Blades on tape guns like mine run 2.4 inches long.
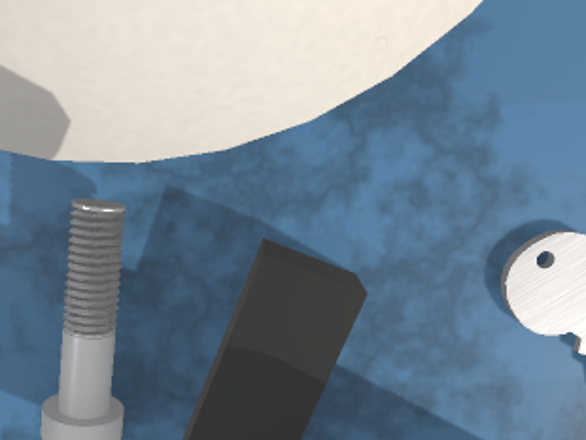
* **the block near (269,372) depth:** 5.4 inches
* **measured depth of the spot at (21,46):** 1.4 inches
